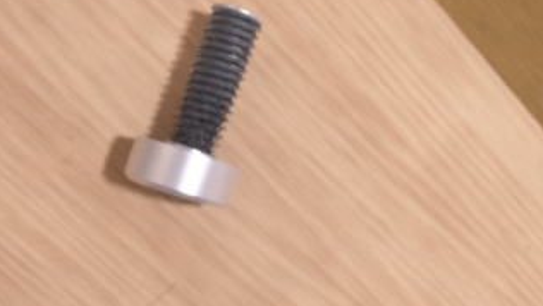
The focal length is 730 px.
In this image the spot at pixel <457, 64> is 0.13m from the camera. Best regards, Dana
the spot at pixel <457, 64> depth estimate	0.13m
